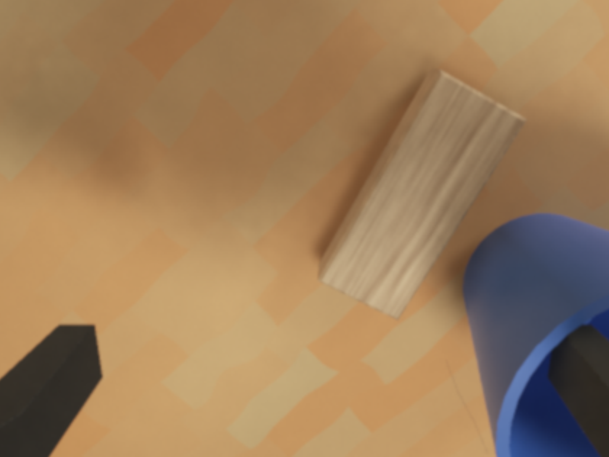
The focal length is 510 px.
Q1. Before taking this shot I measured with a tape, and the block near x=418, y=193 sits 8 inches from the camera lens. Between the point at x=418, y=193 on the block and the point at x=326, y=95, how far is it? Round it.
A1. I get 2 inches.

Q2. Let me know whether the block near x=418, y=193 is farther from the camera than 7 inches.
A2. yes

